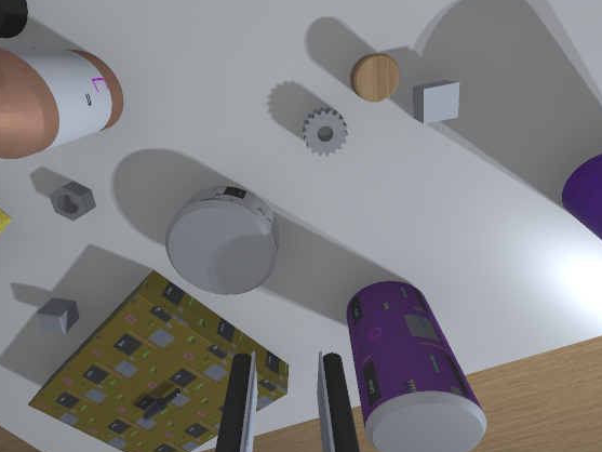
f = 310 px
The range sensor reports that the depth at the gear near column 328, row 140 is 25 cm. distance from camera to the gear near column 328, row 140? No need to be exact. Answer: In camera coordinates, the gear near column 328, row 140 has a depth of 25 cm.
